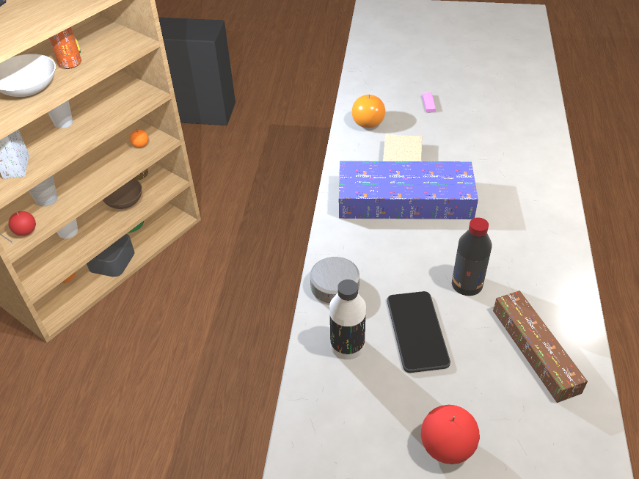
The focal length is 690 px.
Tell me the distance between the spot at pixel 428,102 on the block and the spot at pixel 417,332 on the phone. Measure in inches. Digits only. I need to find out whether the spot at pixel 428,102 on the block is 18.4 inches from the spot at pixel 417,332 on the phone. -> 25.3
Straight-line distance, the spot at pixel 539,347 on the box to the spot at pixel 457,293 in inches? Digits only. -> 7
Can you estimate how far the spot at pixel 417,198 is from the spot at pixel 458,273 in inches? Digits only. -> 7.4
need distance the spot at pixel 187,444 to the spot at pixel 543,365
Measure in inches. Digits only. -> 48.9
